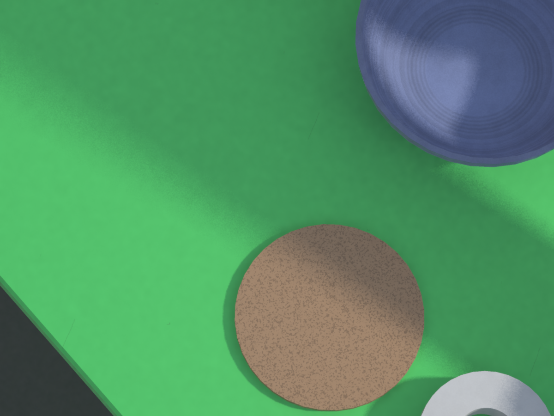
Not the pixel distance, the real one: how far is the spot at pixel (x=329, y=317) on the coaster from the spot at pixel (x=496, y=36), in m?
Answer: 0.181 metres or so.
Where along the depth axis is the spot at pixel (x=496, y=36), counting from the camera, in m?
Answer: I'd say 0.958 metres.
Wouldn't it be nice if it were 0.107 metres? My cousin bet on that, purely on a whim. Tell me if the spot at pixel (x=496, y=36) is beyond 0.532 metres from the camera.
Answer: Yes.
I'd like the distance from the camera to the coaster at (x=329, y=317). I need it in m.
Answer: It's roughly 0.913 metres from the lens.
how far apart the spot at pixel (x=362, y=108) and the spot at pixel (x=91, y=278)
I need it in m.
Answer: It's about 0.171 metres.
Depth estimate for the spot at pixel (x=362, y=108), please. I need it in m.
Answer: 0.949 metres from the camera.
